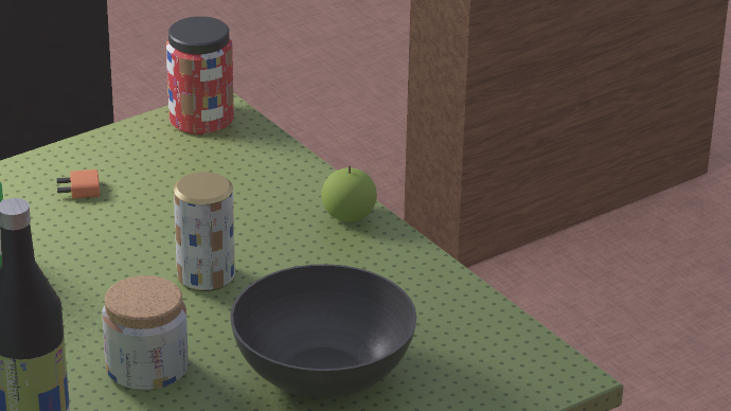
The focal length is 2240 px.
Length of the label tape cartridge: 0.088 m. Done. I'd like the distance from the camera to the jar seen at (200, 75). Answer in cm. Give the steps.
True span ≈ 14.5 cm
Edges: (198, 16), (201, 133)
Span in pixels = sqrt((201 - 198)^2 + (133 - 16)^2) = 117 px
Distance from the camera = focal length * true span / span in pixels = 2240 * 14.5 / 117 = 277.6 cm
